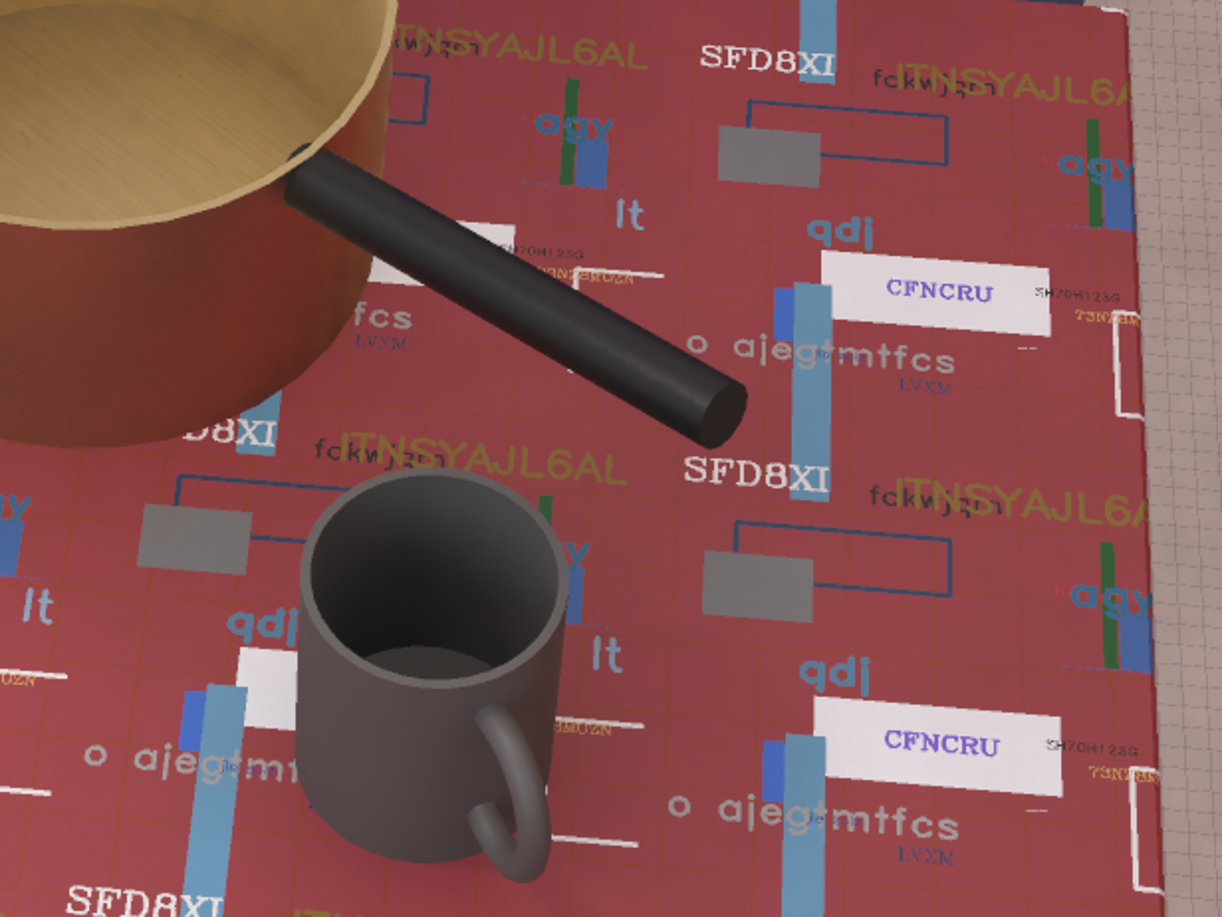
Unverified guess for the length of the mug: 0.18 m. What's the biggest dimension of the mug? About 0.12 m, I think.
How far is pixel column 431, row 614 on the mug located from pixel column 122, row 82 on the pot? 0.25 m or so.
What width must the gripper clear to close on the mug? Just about 0.08 m.
